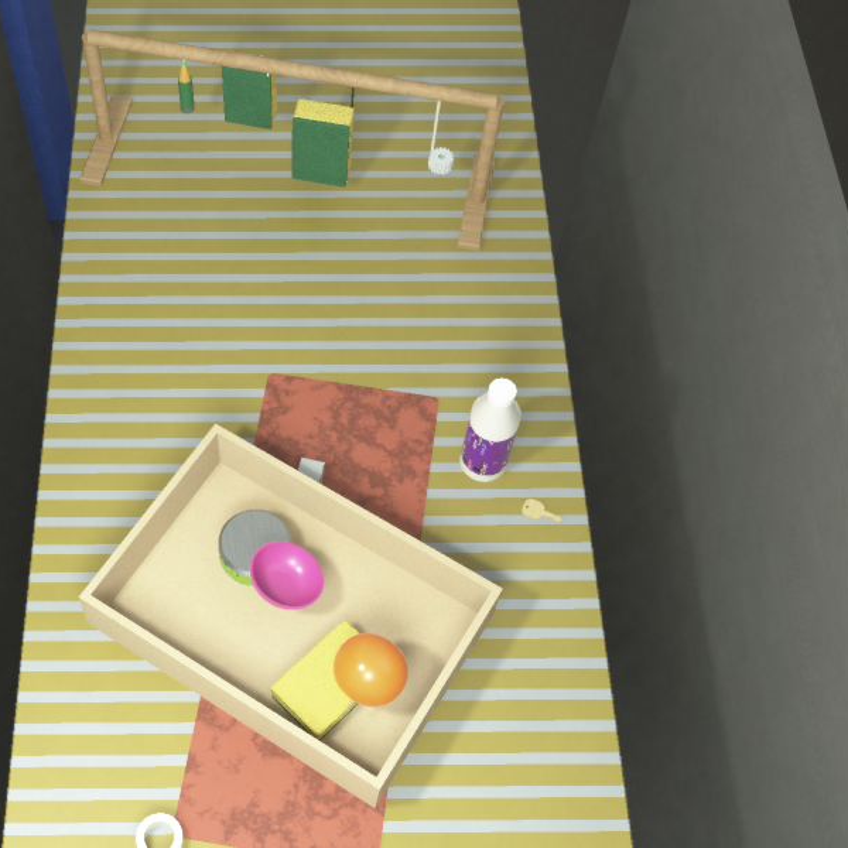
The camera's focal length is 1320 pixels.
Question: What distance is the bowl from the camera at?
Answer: 1.48 meters.

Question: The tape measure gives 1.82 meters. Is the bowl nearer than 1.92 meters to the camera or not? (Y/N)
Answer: Y.

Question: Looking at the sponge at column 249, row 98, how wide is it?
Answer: 0.09 meters.

